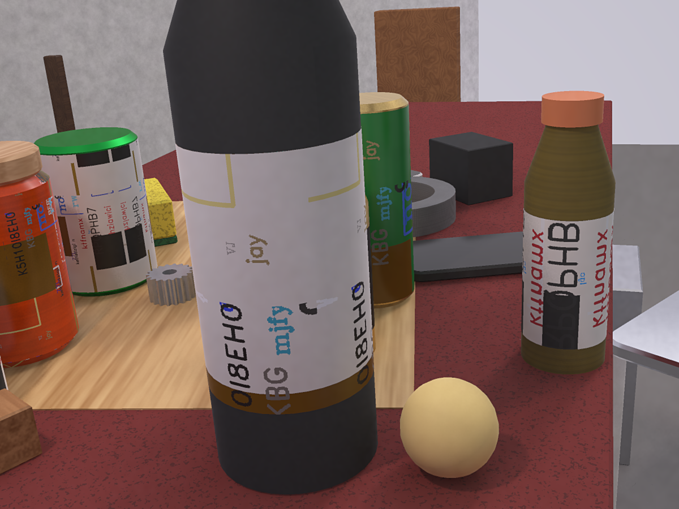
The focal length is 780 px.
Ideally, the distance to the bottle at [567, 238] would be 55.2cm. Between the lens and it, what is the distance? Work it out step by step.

Actual size: about 4.4 cm
Endpoints: (523, 231), (612, 233)
Size in pixels = sqrt((612 - 523)^2 + (233 - 231)^2) = 89 px
Distance from the camera = focal length * actual size / size in pixels = 780 * 4.4 / 89 = 38.6 cm
